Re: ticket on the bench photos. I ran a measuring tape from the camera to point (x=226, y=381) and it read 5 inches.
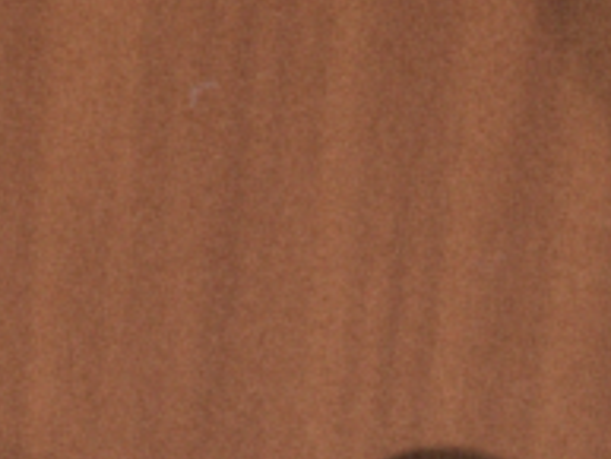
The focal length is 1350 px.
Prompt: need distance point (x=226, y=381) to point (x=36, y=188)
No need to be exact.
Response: around 1 inch

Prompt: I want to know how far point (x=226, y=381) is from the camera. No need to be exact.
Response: 5 inches

